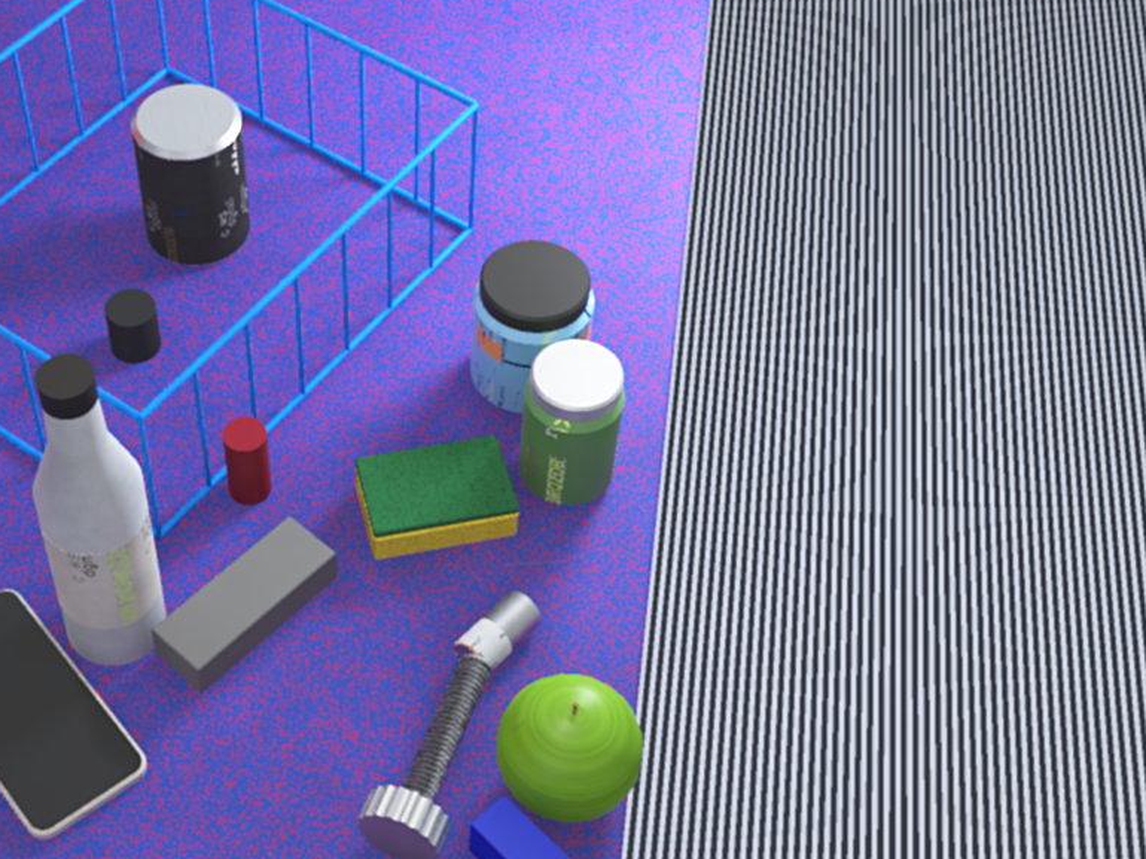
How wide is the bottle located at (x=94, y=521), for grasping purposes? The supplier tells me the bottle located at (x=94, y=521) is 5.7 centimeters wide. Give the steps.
True size = 5.7 cm (from the question)
No estimate is needed, so the answer is 5.7 cm.
